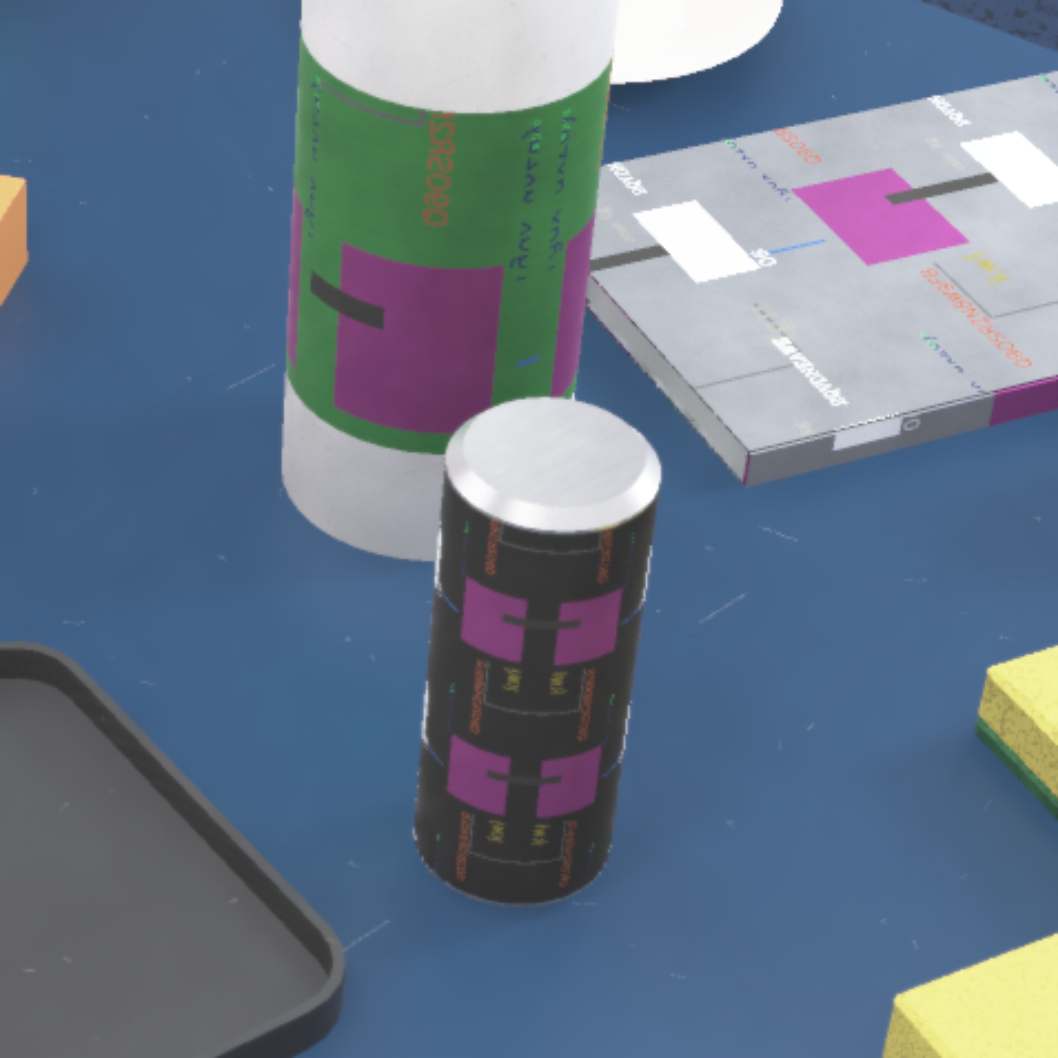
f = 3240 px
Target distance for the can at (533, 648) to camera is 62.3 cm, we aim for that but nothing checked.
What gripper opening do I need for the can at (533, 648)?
approximately 5.1 cm

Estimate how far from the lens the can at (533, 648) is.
approximately 79.7 cm

